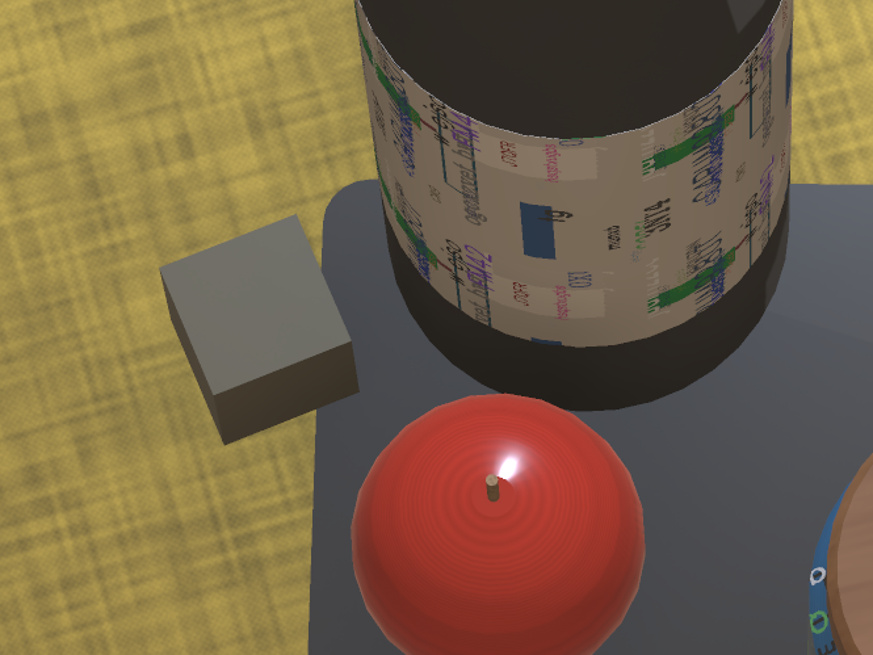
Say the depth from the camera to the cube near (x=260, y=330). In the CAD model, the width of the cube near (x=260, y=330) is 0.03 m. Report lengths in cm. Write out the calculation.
True size = 3.0 cm (your figure)
Opposite edges: (187, 358), (332, 300)
Size in pixels = √((332 − 187)² + (358 − 300)²) = 156 px
Focal length ≈ 6710 px
Distance = focal length × true size / size in pixels = 6710 × 3.0 / 156 = 129.0 cm
